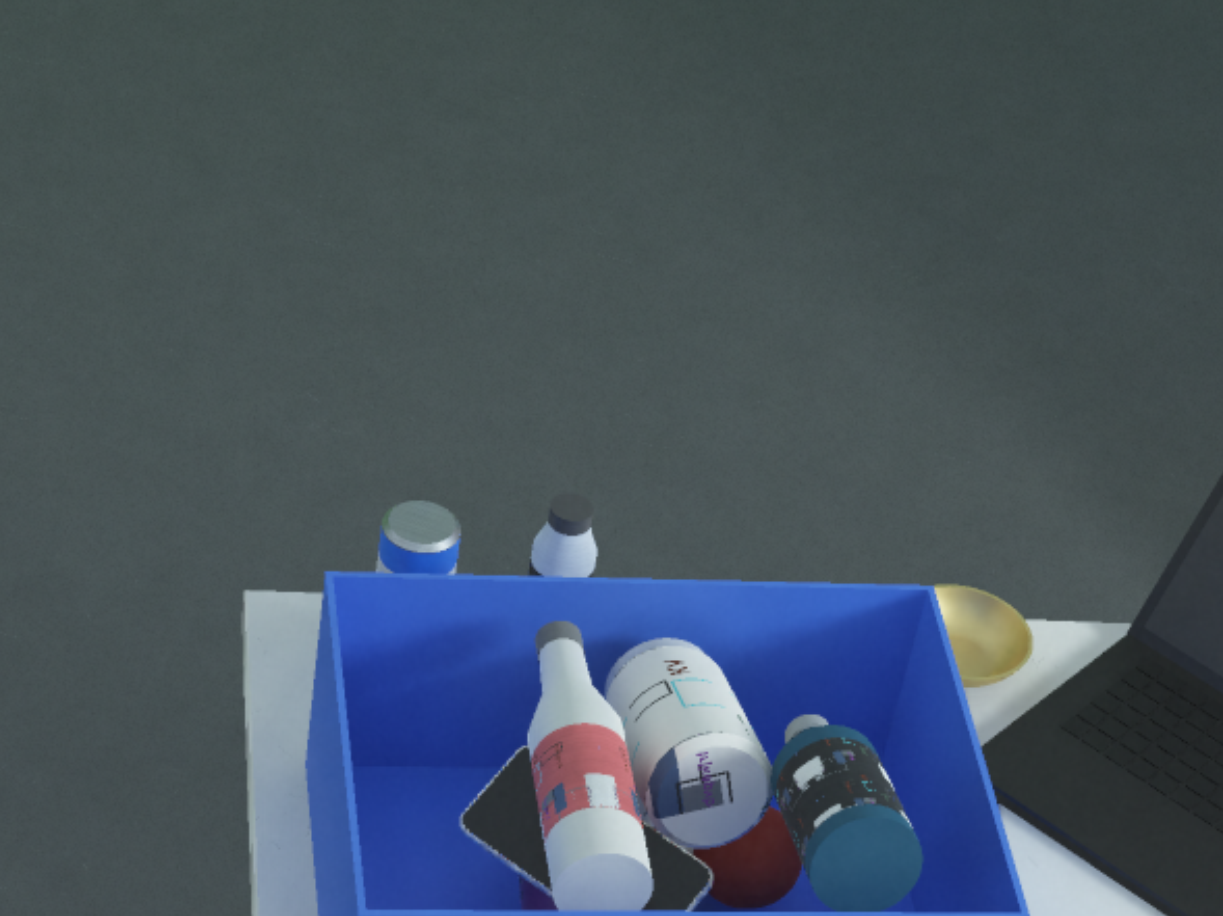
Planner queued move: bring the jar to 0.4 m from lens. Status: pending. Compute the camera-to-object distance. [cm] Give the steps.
Real size ≈ 7.6 cm
Endpoints: (632, 769), (742, 714)
Size in the image = √((742 - 632)² + (769 - 714)²) = 123 px
Focal length ≈ 3320 px
Distance = focal length × real size / size in the image = 3320 × 7.6 / 123 = 205.1 cm
